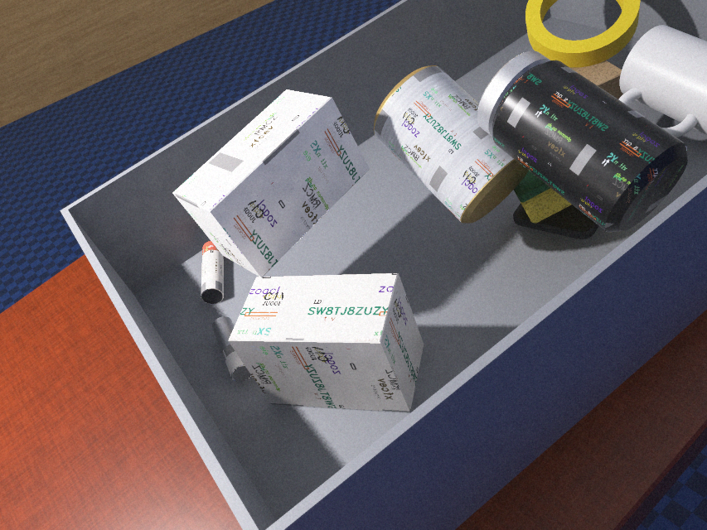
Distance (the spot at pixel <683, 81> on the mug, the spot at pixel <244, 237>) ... 38.1 cm
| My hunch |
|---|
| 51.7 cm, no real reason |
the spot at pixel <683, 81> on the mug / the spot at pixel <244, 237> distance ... 38.1 cm
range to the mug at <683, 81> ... 54.5 cm
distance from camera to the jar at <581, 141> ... 40.1 cm
